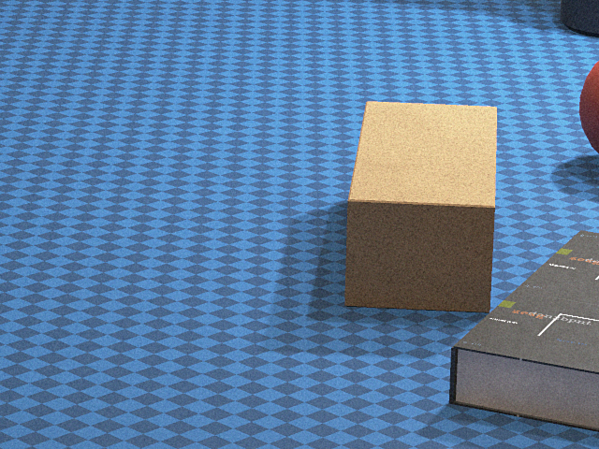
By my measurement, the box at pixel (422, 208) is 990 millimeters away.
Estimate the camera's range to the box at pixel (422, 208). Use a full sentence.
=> The depth at the box at pixel (422, 208) is 990 millimeters.
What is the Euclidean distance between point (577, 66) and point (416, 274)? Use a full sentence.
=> Between point (577, 66) and point (416, 274), the distance is 359 millimeters.
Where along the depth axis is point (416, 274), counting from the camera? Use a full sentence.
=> The depth at point (416, 274) is 999 millimeters.
